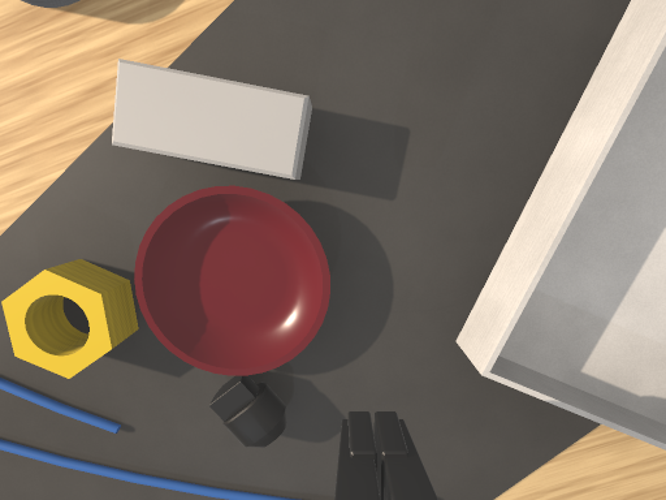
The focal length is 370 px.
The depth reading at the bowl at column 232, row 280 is 16 centimeters.
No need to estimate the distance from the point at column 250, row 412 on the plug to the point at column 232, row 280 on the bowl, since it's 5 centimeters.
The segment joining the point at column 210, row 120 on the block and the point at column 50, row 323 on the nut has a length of 10 centimeters.
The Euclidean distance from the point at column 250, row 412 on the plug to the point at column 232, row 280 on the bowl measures 5 centimeters.
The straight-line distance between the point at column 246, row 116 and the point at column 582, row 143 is 11 centimeters.
